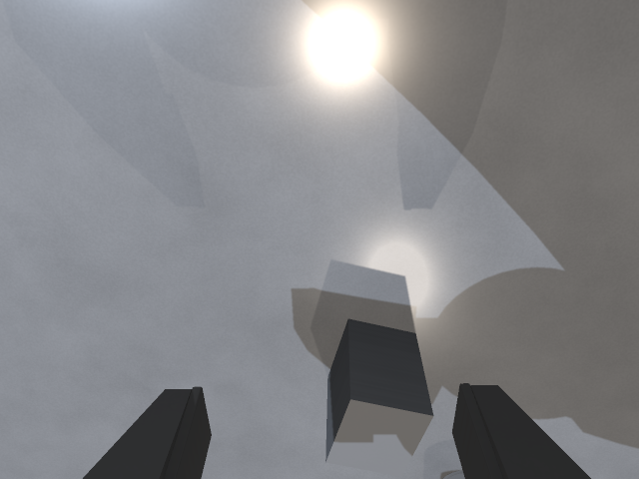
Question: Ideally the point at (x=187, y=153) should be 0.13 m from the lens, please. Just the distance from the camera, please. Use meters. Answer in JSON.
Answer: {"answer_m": 0.144}

